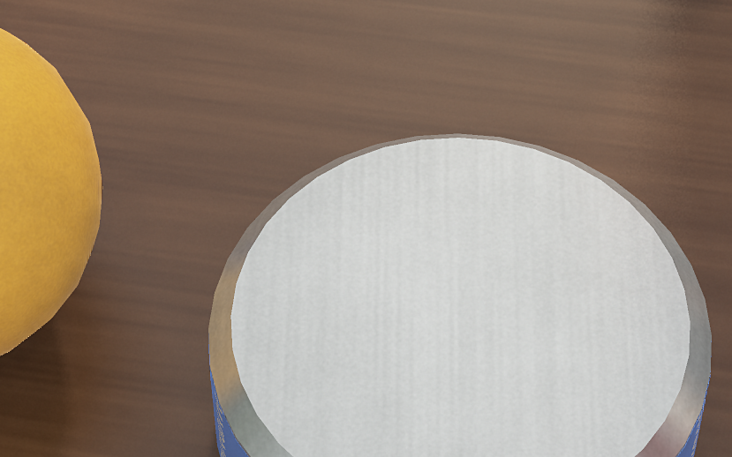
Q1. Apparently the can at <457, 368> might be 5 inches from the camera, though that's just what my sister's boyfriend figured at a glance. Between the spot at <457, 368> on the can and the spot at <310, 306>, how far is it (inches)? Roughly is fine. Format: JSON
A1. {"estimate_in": 1}

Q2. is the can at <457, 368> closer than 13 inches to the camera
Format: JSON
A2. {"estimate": false}

